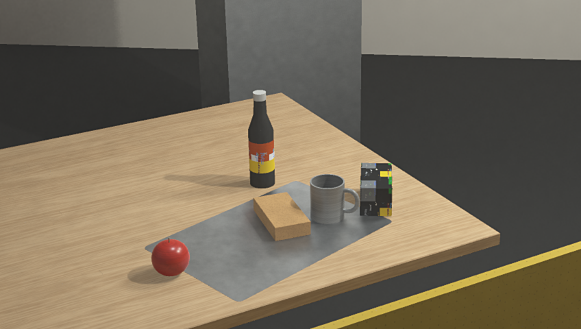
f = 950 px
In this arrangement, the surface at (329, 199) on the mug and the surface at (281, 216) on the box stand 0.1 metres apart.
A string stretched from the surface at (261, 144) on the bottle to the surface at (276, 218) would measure 0.2 metres.
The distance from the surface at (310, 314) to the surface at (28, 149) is 0.9 metres.
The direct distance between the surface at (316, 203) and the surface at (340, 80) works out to 1.5 metres.
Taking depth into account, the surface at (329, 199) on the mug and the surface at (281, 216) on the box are 0.1 metres apart.
